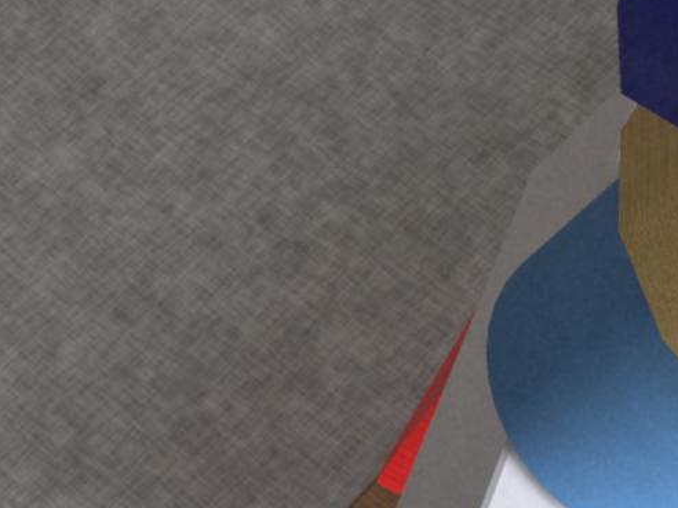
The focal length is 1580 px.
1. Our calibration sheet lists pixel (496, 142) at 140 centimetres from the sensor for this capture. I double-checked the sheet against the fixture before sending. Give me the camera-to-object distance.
140 centimetres
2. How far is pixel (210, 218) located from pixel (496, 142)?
26.2 centimetres
